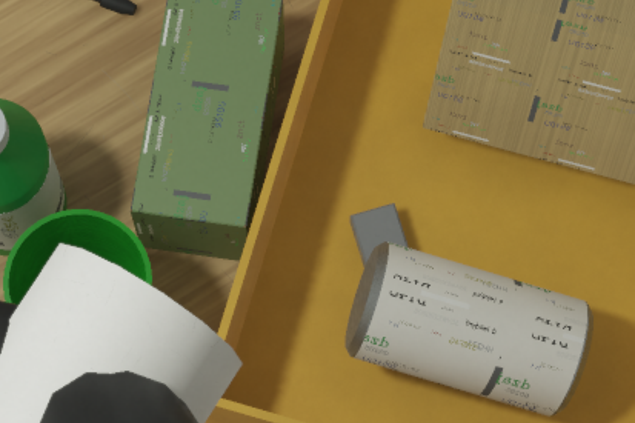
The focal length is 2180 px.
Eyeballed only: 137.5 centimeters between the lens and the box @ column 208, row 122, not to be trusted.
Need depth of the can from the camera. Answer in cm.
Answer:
115.8
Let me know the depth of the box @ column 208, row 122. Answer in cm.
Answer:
119.7
